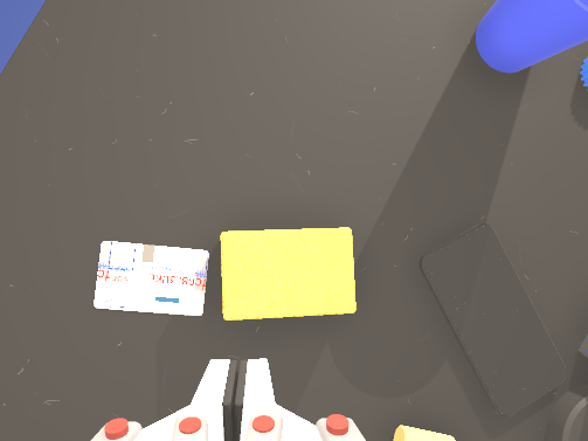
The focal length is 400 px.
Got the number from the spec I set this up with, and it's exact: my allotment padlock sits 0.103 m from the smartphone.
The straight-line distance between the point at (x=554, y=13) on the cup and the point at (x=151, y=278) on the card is 0.359 m.
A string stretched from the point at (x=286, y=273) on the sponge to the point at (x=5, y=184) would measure 0.234 m.
